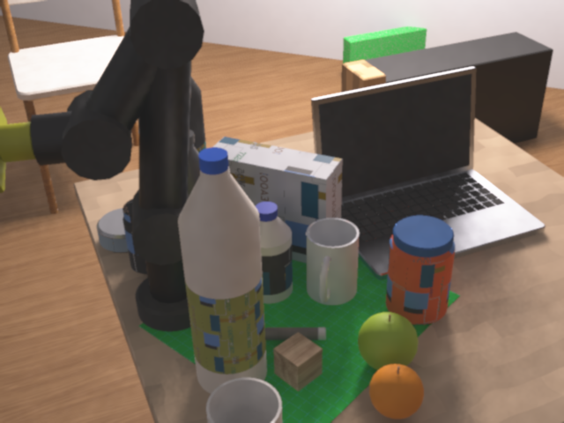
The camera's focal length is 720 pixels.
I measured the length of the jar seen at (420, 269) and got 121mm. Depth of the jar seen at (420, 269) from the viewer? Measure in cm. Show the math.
Physical size = 12.1 cm, as given
Edges: (416, 324), (424, 216)
Size in pixels = √((424 - 416)² + (324 - 216)²) = 108 px
Depth = focal length × physical size / size in pixels = 720 × 12.1 / 108 = 80.7 cm
